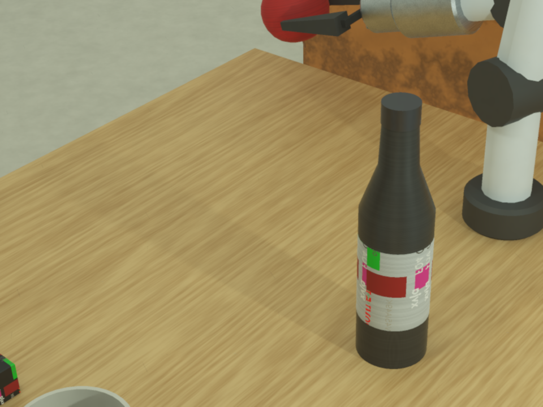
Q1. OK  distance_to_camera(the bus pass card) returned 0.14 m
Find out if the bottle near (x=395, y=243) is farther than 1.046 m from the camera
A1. Nope.

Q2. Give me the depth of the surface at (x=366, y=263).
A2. 0.846 m.

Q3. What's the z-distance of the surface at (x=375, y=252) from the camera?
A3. 0.833 m.

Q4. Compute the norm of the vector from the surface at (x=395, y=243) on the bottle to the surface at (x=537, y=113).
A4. 0.251 m.

